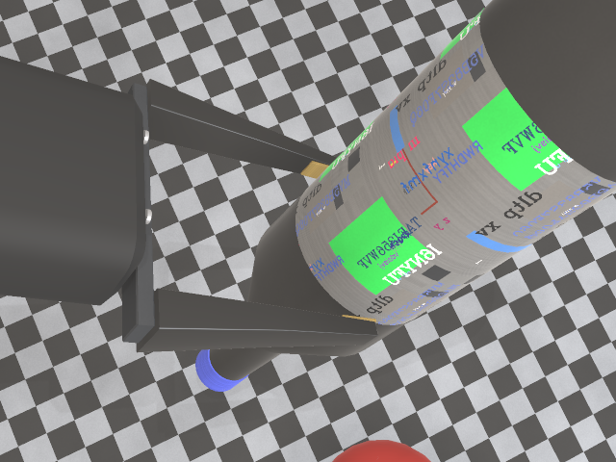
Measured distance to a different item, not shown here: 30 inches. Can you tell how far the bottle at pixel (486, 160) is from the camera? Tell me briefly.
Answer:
7.8 inches.
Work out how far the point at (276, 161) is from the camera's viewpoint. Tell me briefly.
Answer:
It's about 11.3 inches away.
